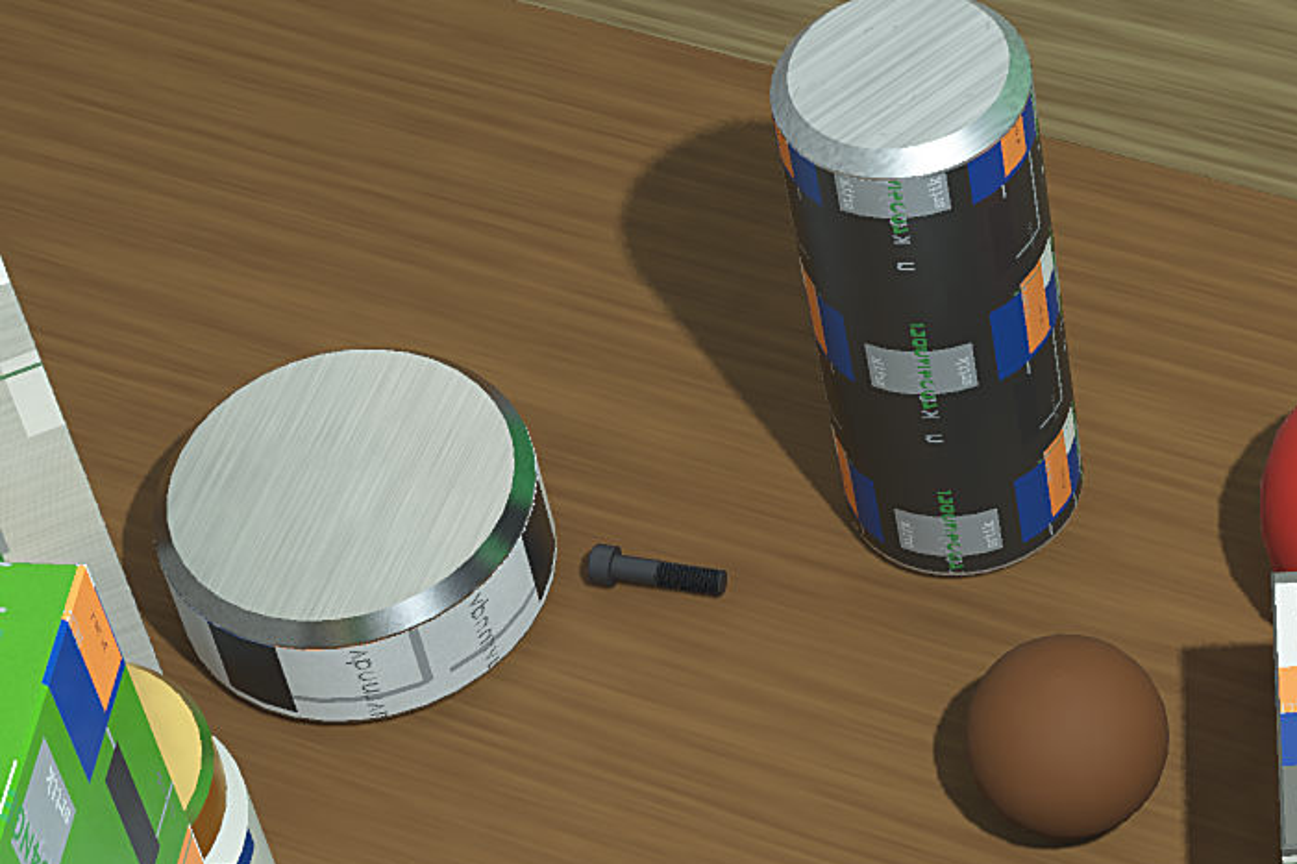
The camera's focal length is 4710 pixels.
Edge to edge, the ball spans 4.2 centimeters.
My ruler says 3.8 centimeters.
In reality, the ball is 3.8 centimeters wide.
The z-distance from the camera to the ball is 86.1 centimeters.
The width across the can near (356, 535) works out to 7.5 centimeters.
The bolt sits 93.4 centimeters from the camera.
